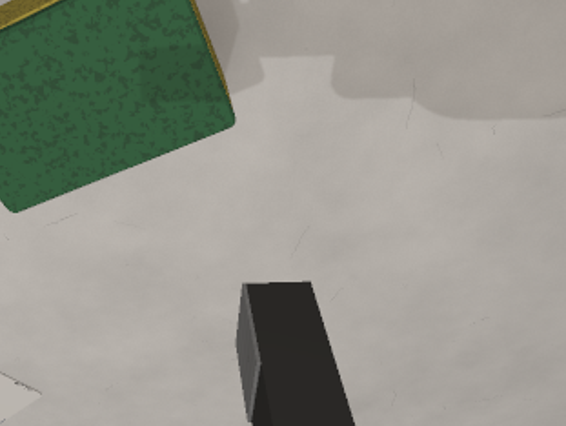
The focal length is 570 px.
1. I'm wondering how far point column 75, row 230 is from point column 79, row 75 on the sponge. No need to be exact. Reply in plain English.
The distance from point column 79, row 75 on the sponge to point column 75, row 230 is 10 centimetres.
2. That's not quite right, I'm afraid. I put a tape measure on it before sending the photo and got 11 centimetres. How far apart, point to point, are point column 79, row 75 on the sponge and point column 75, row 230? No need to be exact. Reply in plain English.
Point column 79, row 75 on the sponge and point column 75, row 230 are 11 centimetres apart.
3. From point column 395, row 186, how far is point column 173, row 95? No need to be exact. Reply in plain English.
The direct distance between point column 395, row 186 and point column 173, row 95 works out to 14 centimetres.
